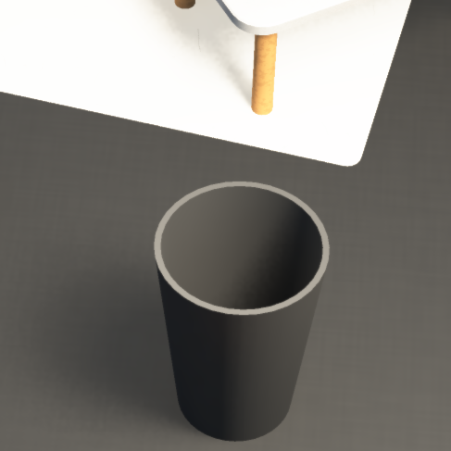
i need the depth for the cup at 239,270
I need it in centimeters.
114.4 centimetres
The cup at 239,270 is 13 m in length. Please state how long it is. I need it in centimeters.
Roughly 12.8 centimetres. The 13 m figure must have the wrong number or unit.
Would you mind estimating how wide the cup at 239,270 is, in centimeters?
7.3 centimetres
